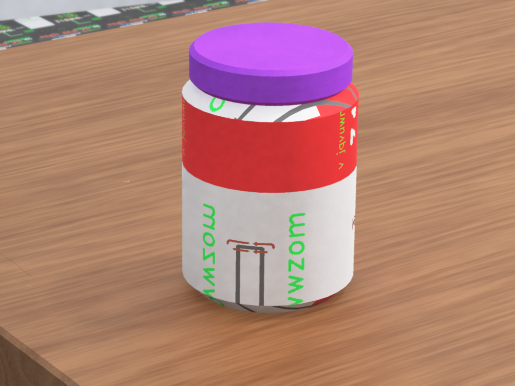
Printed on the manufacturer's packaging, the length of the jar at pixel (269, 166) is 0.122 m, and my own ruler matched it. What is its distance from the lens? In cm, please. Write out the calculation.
Real span = 12.2 cm (as stated)
Endpoints: (270, 22), (270, 312)
Apparent span = 312 - 22 = 290 px
Focal length ≈ 2060 px
Distance = focal length × real span / apparent span = 2060 × 12.2 / 290 = 86.7 cm
